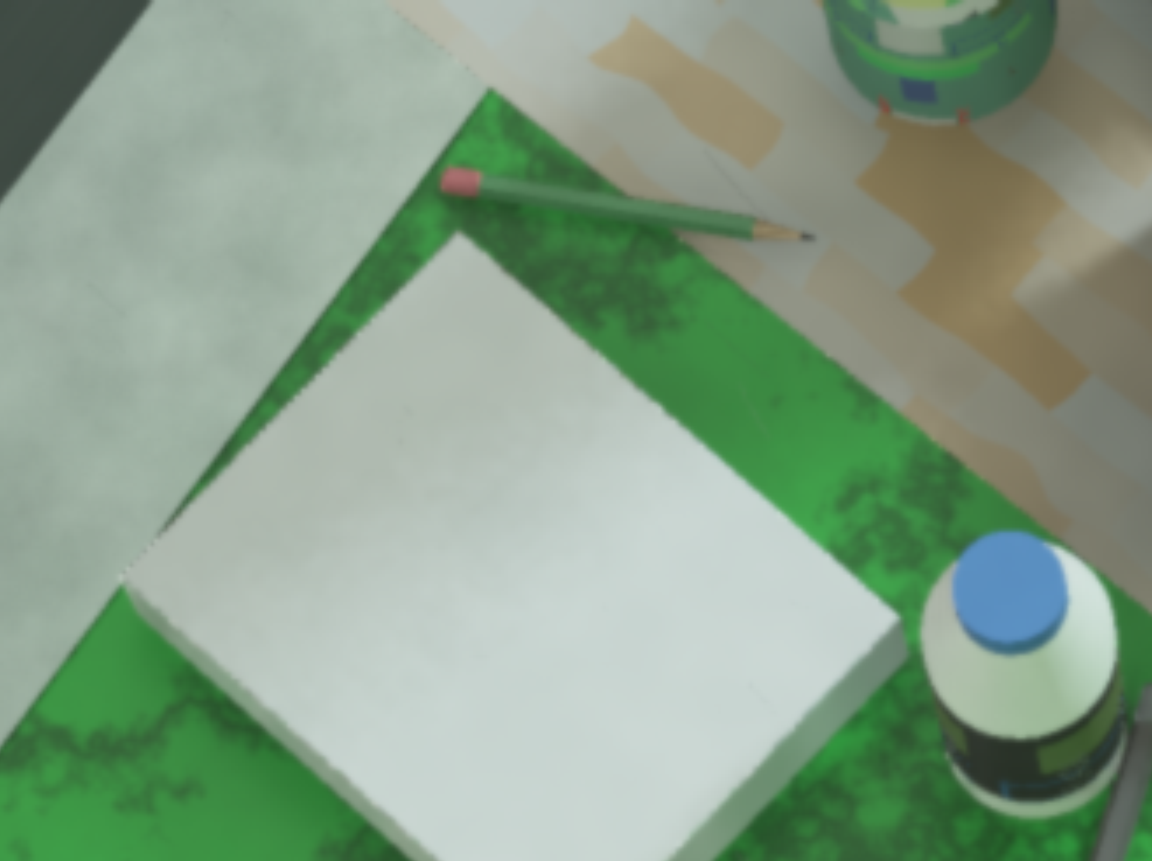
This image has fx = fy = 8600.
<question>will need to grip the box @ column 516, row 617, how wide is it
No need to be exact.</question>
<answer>roughly 17cm</answer>
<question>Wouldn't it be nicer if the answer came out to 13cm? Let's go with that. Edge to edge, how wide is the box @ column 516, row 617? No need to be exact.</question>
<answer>roughly 17cm</answer>
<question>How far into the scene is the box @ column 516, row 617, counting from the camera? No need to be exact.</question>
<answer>roughly 234cm</answer>
